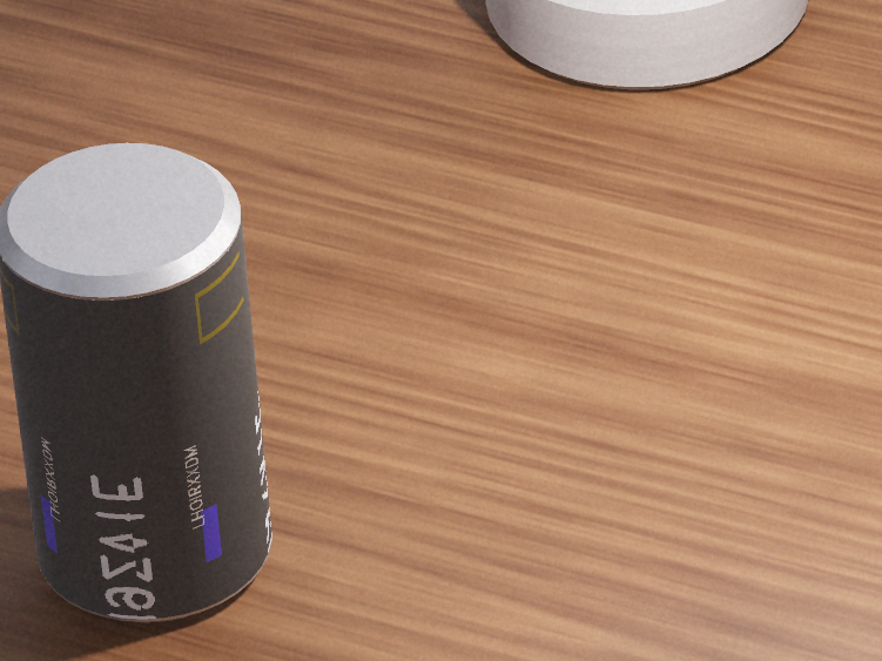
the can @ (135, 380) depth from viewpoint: 1.4 m
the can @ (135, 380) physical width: 0.06 m
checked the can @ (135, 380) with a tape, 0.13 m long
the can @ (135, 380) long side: 0.13 m
